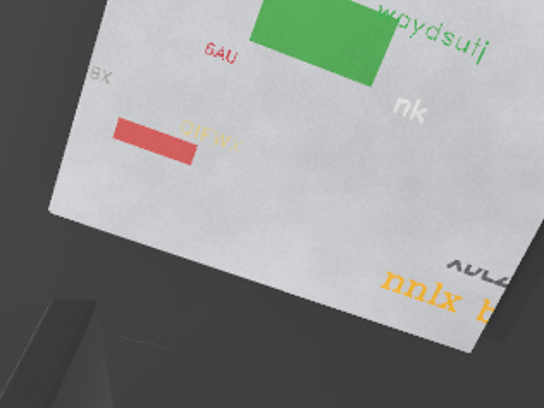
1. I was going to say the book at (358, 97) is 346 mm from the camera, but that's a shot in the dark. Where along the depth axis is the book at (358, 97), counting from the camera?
roughly 256 mm
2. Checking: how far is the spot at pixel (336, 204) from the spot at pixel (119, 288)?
roughly 75 mm
